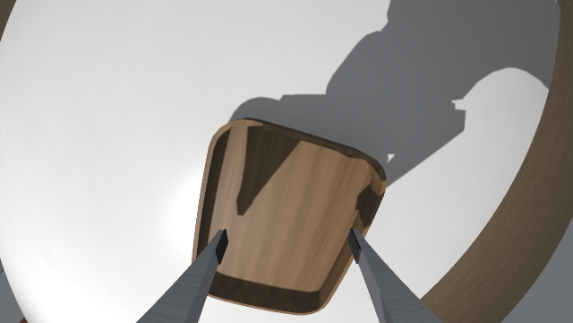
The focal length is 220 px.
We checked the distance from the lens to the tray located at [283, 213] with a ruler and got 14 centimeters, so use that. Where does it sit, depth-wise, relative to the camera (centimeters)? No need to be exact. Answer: 14 centimeters
